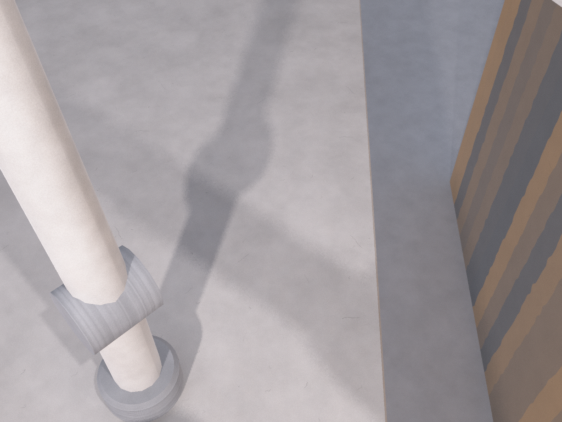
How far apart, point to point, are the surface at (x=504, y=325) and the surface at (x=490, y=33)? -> 51.9 inches
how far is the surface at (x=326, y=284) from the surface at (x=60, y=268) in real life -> 11.9 inches
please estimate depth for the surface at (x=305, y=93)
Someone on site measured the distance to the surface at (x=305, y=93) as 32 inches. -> 32 inches
